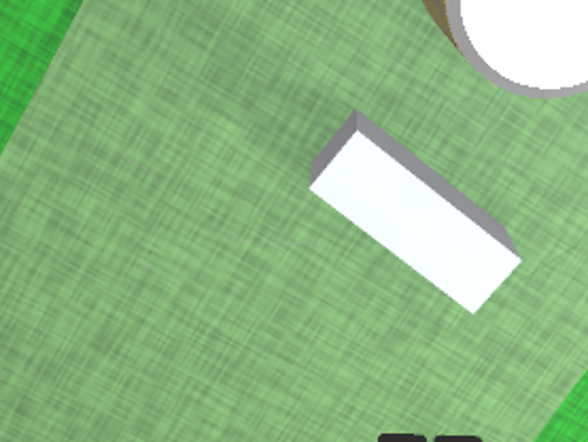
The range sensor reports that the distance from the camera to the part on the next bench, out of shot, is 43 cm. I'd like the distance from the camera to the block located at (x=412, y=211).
~37.8 cm
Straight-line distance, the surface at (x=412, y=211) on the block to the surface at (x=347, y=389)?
~11.7 cm
